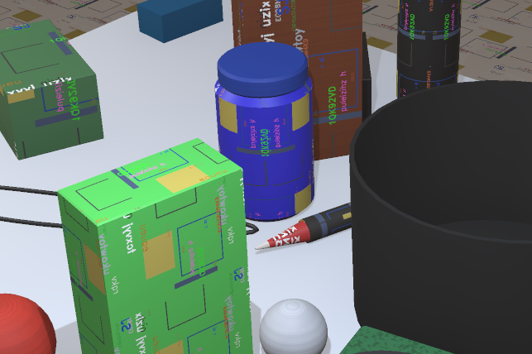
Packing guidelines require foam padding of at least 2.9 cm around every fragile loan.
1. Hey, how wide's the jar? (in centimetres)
My estimate is 6.9 cm.
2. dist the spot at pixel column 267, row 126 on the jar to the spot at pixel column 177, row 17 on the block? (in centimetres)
That's roughly 36.1 cm.
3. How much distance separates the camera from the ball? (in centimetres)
Roughly 72.7 cm from the viewpoint.
